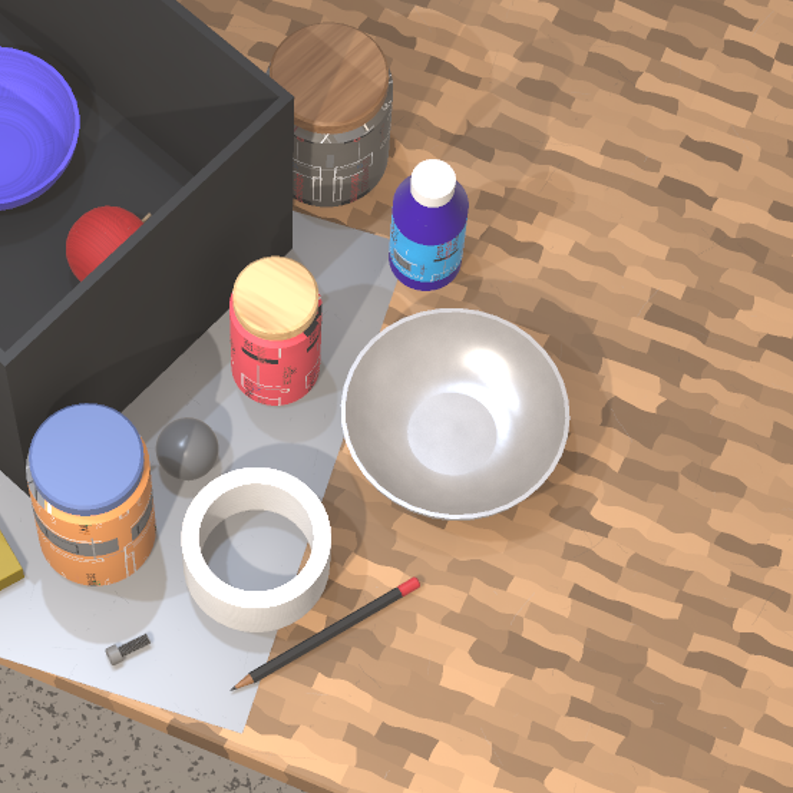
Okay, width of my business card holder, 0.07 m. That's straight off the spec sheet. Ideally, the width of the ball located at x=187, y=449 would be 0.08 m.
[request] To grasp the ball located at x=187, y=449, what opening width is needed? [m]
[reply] 0.04 m
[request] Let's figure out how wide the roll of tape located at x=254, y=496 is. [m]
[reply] 0.1 m
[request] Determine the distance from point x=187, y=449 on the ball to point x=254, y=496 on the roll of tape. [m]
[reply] 0.06 m
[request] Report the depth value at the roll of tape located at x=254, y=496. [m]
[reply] 1.98 m
